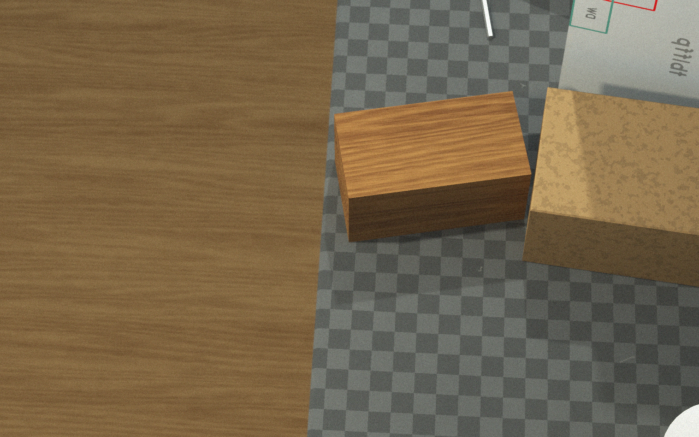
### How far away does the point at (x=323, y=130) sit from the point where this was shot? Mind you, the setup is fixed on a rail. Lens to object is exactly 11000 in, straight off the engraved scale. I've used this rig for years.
11000 in can't be right. It looks like about 84.8 in.

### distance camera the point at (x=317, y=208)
82.9 in

